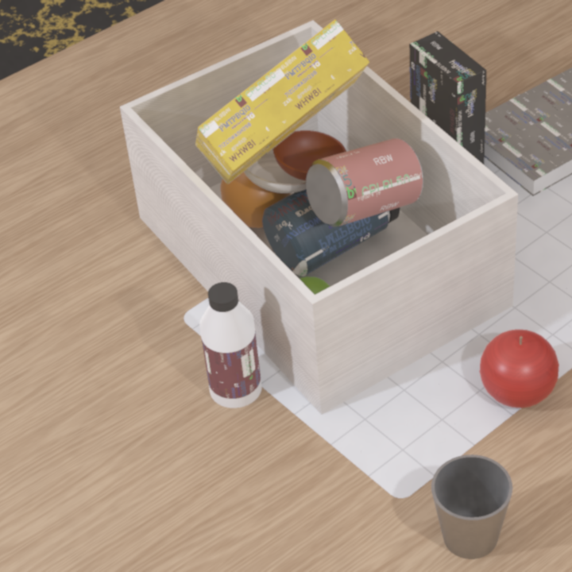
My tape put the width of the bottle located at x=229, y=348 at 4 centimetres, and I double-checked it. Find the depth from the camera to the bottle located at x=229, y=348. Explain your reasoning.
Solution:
Physical size = 4.0 cm (from the question)
Edges: (203, 348), (256, 341)
Apparent size = √((256 - 203)² + (348 - 341)²) = 53 px
Focal length ≈ 1620 px
Depth = focal length · physical size / apparent size = 1620 · 4.0 / 53 = 122.3 cm
